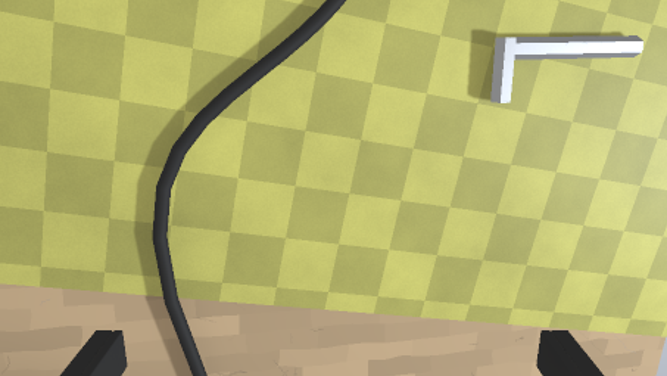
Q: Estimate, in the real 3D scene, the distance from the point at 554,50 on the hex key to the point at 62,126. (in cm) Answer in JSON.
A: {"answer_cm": 20.4}
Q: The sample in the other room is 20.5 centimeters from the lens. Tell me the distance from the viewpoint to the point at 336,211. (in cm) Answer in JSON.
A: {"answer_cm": 21.8}
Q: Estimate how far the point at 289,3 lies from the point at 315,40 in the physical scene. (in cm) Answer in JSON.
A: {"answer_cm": 1.7}
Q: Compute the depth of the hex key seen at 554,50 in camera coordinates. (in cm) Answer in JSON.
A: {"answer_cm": 20.5}
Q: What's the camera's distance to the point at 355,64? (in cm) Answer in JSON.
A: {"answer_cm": 20}
